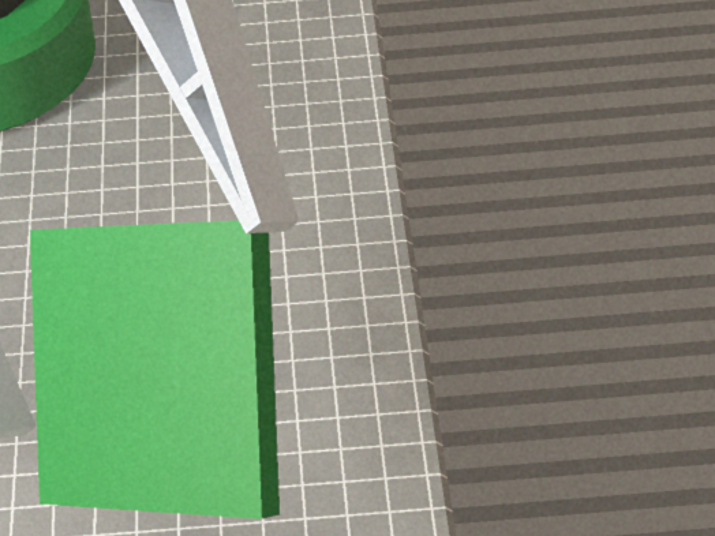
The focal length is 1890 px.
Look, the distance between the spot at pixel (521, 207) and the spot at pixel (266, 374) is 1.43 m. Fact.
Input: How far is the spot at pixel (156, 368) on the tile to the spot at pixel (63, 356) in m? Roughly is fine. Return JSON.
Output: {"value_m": 0.02}
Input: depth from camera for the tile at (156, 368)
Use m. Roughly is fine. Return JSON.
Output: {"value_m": 0.35}
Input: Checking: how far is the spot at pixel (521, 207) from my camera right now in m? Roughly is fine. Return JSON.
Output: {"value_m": 1.76}
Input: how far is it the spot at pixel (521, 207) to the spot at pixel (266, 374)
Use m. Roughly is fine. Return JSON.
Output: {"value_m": 1.43}
